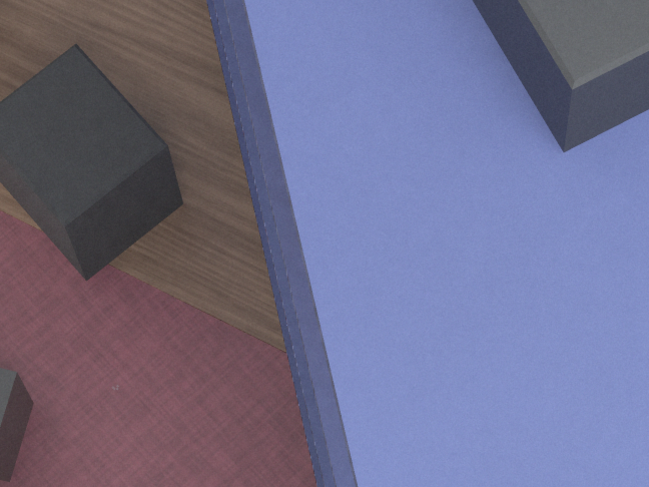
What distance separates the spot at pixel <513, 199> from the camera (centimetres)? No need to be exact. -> 38 centimeters
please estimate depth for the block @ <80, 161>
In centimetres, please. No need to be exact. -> 82 centimeters
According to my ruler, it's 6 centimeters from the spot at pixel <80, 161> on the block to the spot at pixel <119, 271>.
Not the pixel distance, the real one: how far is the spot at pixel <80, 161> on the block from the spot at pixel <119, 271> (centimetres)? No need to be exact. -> 6 centimeters
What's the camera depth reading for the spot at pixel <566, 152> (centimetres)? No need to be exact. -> 38 centimeters
